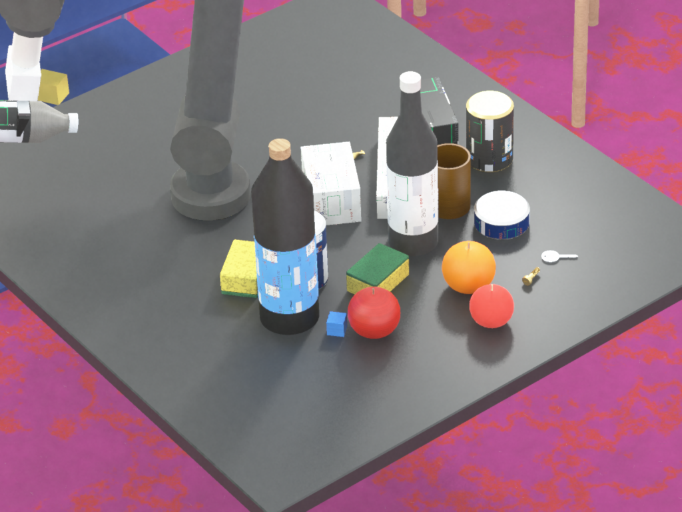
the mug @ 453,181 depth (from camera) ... 3.87 m
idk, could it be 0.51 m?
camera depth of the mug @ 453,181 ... 3.87 m
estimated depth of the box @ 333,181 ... 3.9 m
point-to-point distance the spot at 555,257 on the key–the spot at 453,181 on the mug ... 0.19 m
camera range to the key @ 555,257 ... 3.83 m
